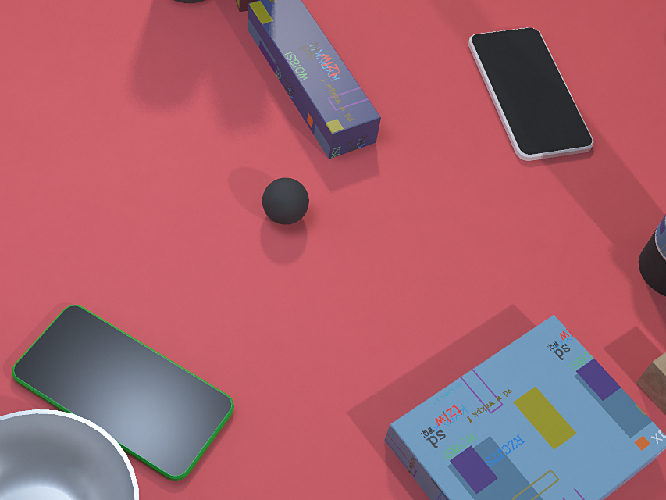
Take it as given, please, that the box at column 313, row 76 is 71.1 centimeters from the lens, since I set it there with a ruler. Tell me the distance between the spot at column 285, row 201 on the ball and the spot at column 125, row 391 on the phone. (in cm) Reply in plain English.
16 centimetres

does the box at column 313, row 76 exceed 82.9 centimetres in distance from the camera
no

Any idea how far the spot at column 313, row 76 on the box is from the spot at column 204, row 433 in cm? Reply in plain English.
Straight line: 27.5 centimetres.

